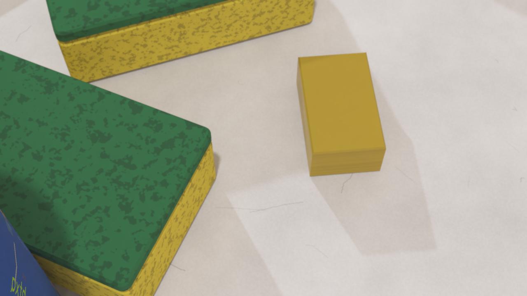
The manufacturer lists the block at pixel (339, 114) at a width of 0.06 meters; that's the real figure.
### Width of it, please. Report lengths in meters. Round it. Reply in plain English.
0.06 meters, as you mentioned.

